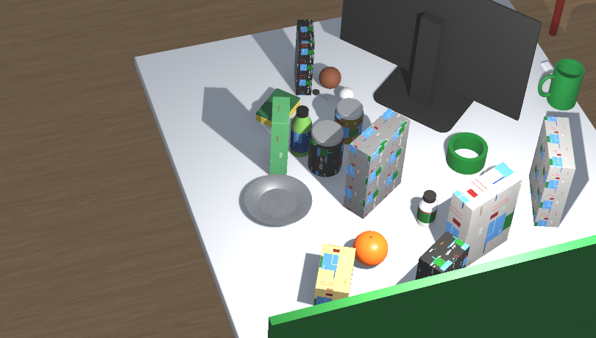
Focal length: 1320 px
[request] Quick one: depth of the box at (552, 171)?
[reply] Approximately 2.94 m.
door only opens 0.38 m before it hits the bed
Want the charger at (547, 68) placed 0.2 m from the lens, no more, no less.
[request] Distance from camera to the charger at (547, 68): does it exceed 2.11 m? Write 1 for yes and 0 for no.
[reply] 1
